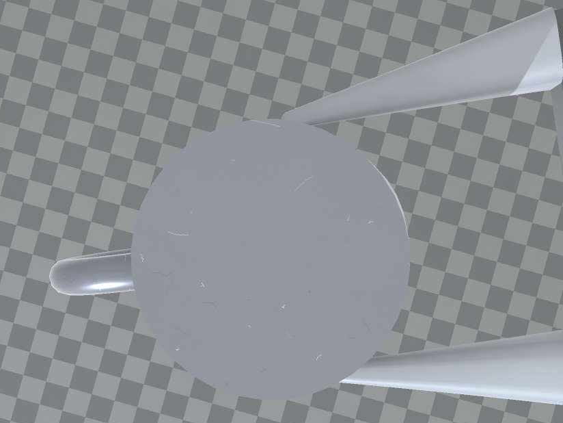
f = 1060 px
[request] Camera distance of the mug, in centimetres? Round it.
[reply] About 25 cm.
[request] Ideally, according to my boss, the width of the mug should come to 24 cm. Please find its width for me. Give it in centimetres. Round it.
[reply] About 7 cm.
